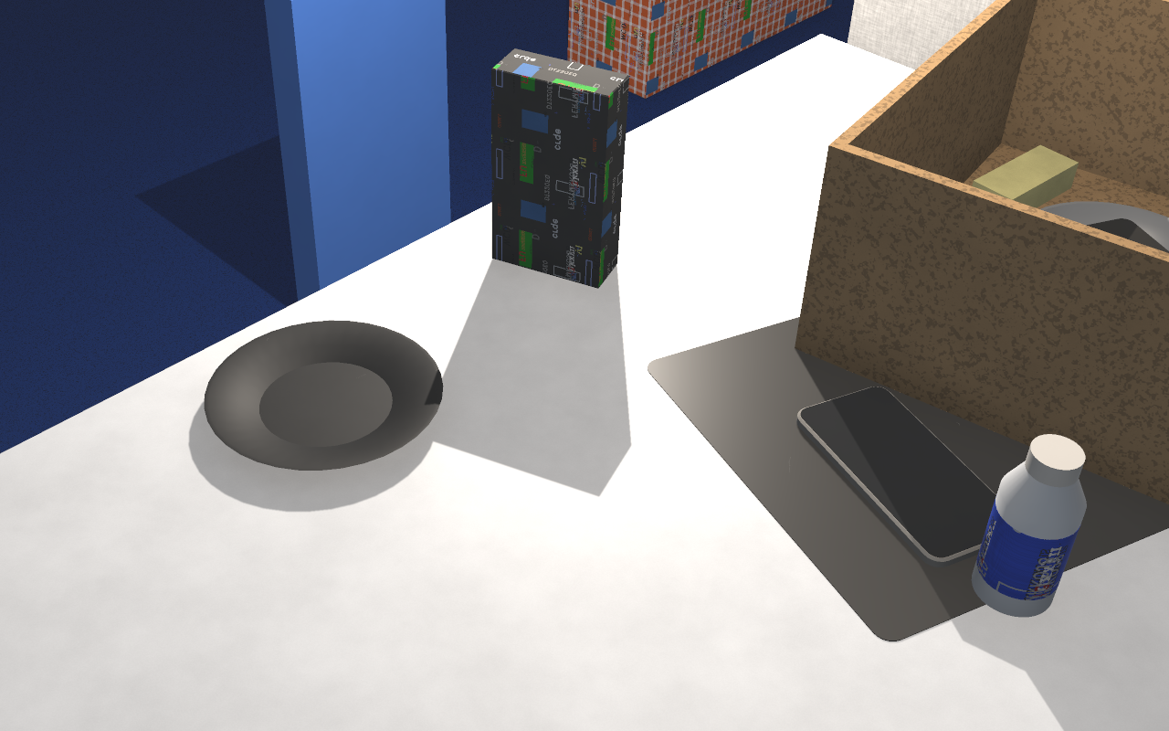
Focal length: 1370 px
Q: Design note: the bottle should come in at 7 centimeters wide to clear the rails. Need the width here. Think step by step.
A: Distance ≈ 78.6 cm
Edges: (992, 511), (1075, 539)
Apparent size = √((1075 - 992)² + (539 - 511)²) = 88 px
True size = distance × apparent size / focal length = 78.6 × 88 / 1370 = 5.0 cm
